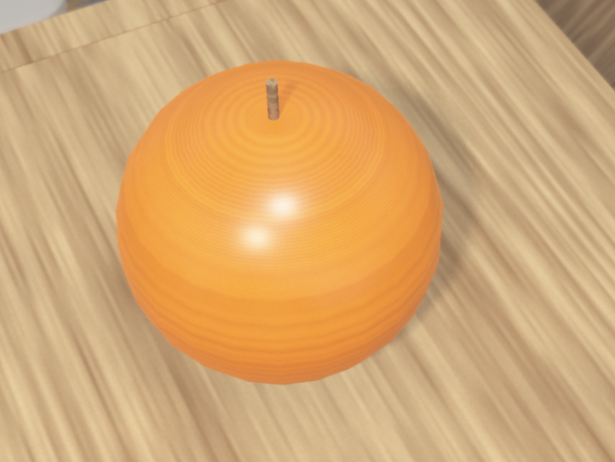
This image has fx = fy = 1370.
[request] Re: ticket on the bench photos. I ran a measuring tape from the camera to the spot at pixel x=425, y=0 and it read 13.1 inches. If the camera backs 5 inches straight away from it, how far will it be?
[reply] It works out to 18.1 inches.
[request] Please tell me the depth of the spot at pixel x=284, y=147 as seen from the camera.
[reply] The depth is 9 inches.
